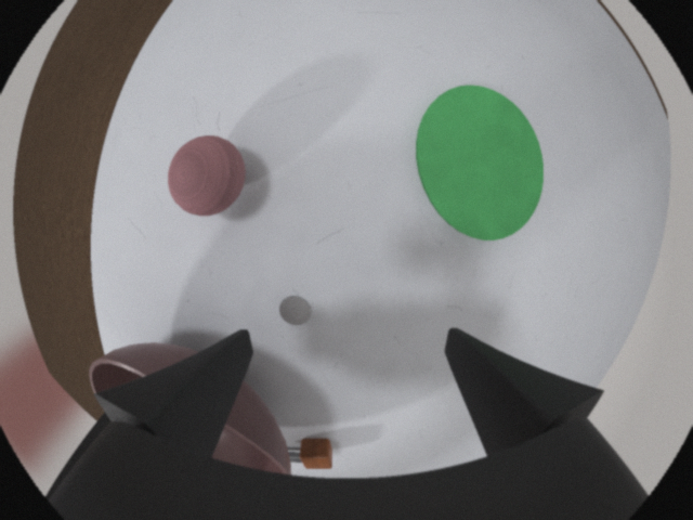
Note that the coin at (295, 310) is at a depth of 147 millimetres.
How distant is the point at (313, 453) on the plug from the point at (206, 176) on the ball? Straight line: 233 millimetres.
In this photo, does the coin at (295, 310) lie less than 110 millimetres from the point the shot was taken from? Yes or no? no
